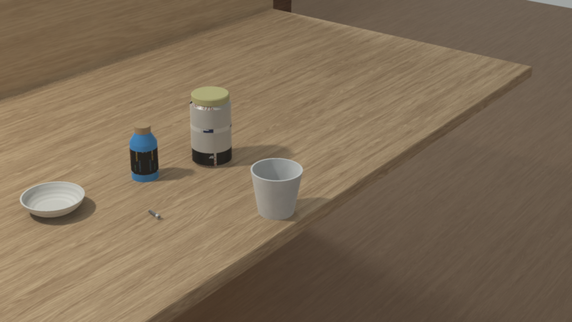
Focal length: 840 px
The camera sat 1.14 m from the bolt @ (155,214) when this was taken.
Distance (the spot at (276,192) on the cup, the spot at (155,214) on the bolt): 0.17 m
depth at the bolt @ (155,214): 1.14 m
